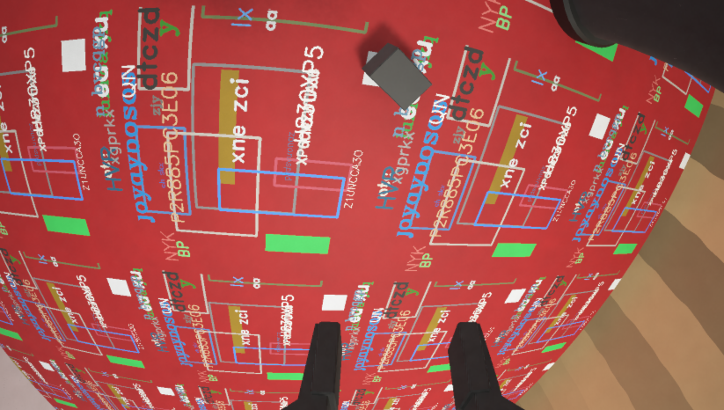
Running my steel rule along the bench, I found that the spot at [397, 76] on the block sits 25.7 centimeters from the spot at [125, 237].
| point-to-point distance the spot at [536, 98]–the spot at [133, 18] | 30.3 centimeters |
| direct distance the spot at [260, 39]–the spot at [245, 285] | 21.4 centimeters |
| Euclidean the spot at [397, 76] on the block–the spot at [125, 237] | 25.7 centimeters |
